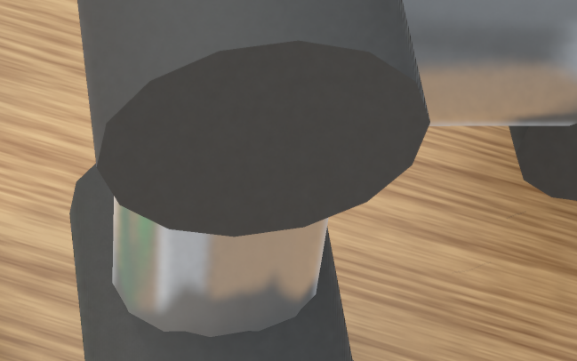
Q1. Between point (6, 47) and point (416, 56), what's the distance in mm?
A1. Straight line: 378 mm.

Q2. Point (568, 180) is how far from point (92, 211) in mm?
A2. About 217 mm apart.

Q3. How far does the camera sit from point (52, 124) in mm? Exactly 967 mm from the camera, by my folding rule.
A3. 967 mm from the camera.

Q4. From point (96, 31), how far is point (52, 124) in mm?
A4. It comes to 384 mm.

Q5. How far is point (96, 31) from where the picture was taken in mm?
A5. The depth is 588 mm.

